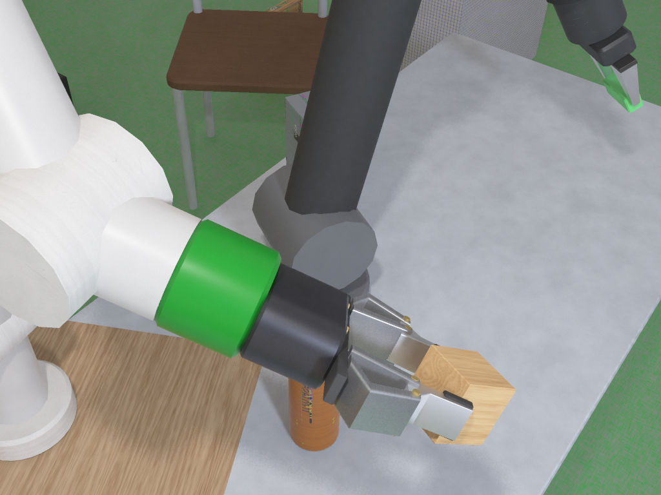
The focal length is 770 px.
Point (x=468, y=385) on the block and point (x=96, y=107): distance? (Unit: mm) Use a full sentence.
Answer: The direct distance between point (x=468, y=385) on the block and point (x=96, y=107) works out to 2581 millimetres.
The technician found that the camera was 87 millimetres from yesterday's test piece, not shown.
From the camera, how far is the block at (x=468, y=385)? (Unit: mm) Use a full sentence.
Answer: The block at (x=468, y=385) is at a depth of 429 millimetres.
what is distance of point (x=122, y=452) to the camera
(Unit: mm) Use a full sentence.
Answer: Point (x=122, y=452) sits 808 millimetres from the camera.
